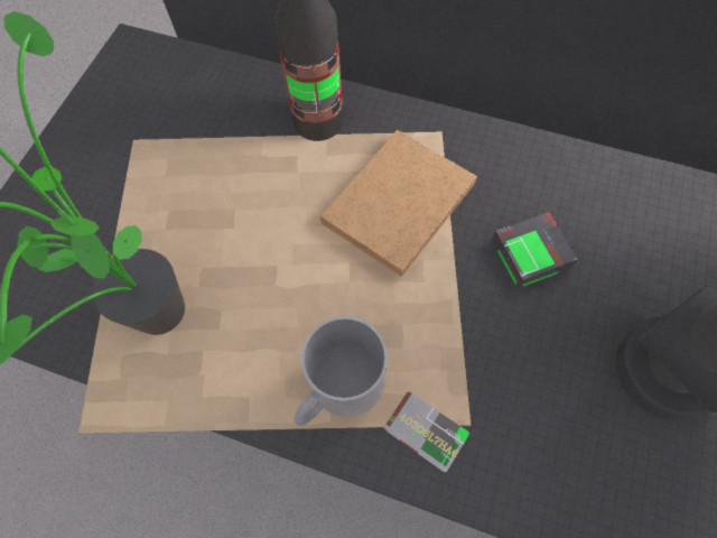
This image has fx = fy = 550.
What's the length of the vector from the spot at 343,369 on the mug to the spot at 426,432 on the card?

Around 123 mm

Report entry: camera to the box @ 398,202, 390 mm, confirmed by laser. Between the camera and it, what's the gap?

390 mm

